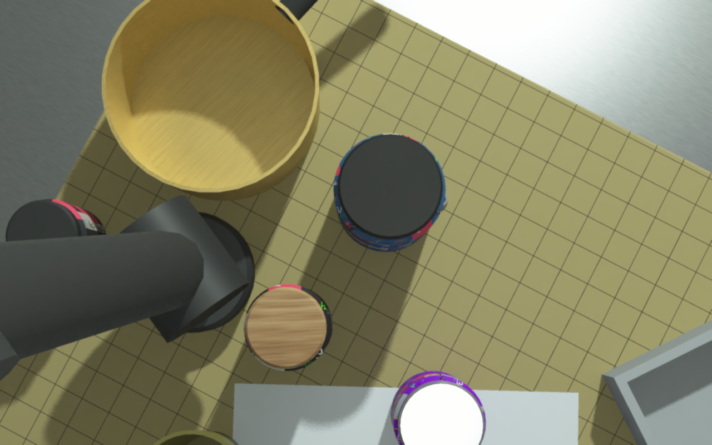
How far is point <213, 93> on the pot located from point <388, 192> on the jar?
8.6 inches

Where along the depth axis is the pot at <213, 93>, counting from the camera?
37.5 inches

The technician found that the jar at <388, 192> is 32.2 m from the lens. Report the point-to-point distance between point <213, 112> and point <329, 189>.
4.7 inches

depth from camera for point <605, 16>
72 inches

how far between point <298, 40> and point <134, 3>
39.4 inches

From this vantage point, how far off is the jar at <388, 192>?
32.2 m can't be right. It looks like about 32.2 inches.

